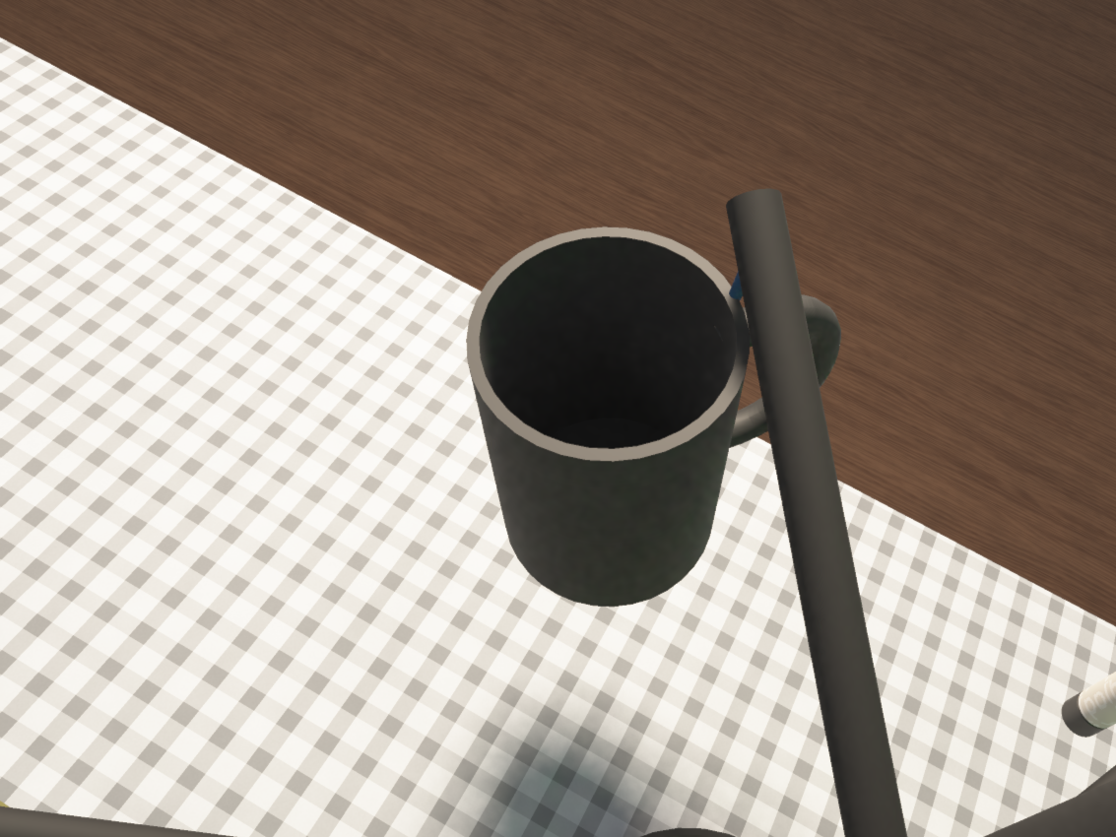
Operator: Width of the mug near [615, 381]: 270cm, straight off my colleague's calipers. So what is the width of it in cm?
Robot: 270cm can't be right. It looks like about 6.2cm.
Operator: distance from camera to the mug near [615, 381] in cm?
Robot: About 30.3cm.
